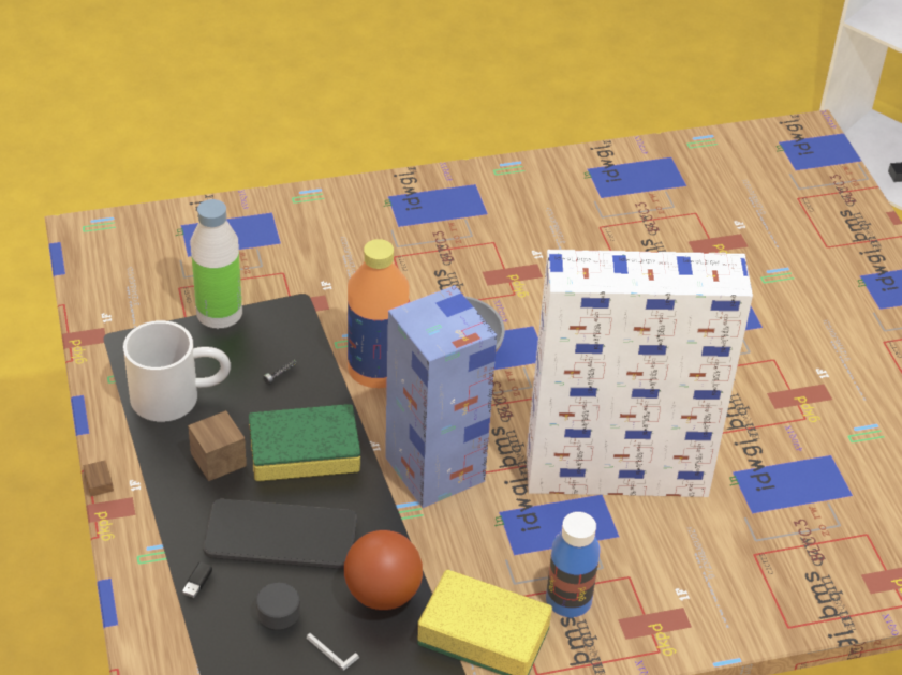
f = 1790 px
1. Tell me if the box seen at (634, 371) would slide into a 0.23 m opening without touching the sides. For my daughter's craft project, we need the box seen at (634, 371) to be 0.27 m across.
yes
